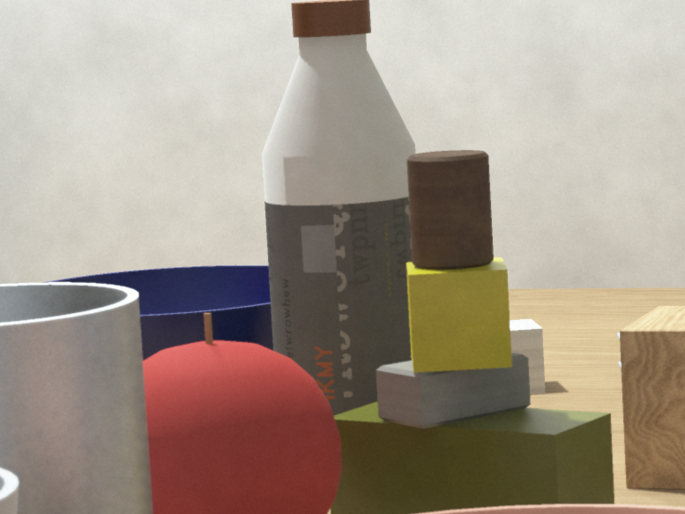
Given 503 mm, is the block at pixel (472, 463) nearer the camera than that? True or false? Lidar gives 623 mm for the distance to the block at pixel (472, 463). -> false
